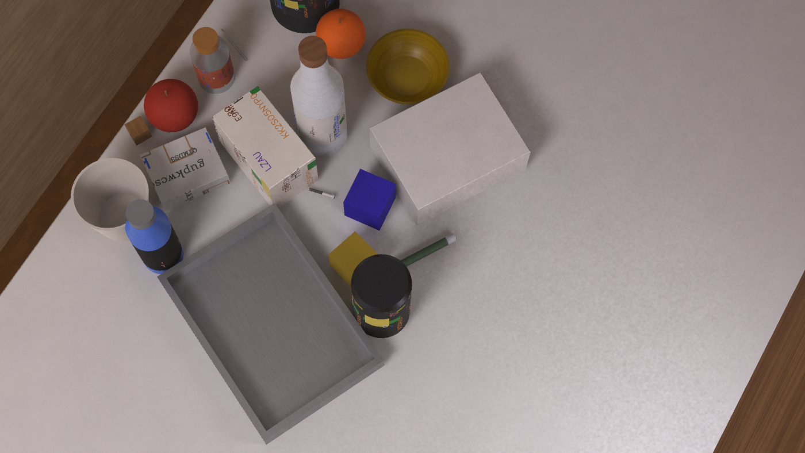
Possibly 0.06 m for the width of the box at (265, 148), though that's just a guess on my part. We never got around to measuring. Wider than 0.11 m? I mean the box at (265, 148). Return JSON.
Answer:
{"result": false}
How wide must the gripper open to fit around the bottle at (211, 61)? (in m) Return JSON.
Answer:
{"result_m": 0.04}
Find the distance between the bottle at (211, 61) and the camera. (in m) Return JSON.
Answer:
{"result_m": 1.47}
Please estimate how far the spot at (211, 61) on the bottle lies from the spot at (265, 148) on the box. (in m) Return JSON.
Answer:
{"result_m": 0.13}
